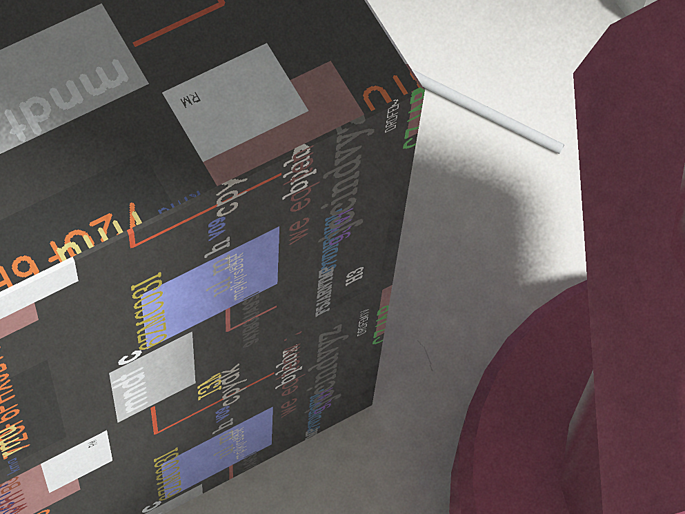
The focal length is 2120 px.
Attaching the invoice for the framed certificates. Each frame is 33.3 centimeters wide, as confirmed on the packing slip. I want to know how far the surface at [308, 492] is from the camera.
64.2 centimeters
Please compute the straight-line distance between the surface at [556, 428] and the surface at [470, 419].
2.5 centimeters
